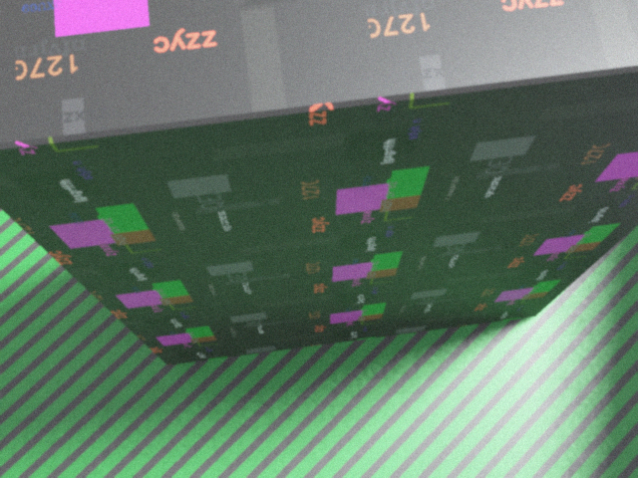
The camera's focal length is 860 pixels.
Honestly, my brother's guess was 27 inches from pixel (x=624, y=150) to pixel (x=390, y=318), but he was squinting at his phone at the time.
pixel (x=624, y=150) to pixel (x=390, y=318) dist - 6 inches.
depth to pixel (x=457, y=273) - 11 inches.
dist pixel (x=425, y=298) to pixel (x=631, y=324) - 4 inches.
